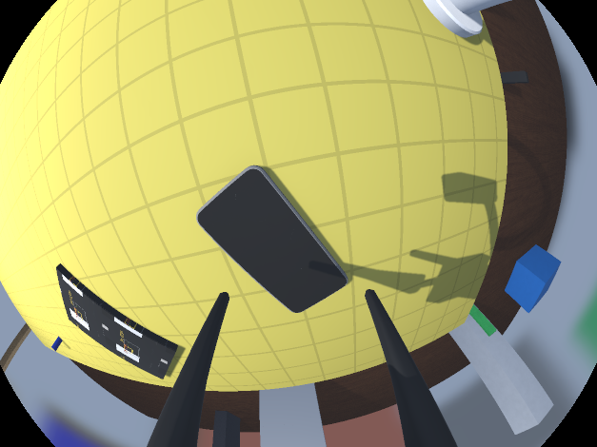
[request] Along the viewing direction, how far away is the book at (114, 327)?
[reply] 19.2 centimeters
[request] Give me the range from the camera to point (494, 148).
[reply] 16.3 centimeters
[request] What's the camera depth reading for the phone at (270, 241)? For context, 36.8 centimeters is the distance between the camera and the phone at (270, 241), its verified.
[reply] 36.8 centimeters
